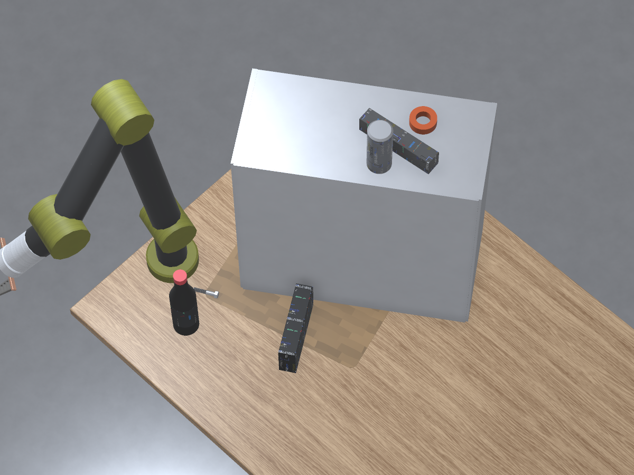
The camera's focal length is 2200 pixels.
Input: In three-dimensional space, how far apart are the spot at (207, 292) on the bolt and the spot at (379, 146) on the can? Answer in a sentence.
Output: Measured in 3D, the distance from the spot at (207, 292) on the bolt to the spot at (379, 146) on the can is 2.5 feet.
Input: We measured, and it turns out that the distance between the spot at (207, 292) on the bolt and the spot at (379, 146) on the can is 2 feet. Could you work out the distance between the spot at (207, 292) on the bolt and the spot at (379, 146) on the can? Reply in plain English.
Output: Straight-line distance, the spot at (207, 292) on the bolt to the spot at (379, 146) on the can: 2 feet.
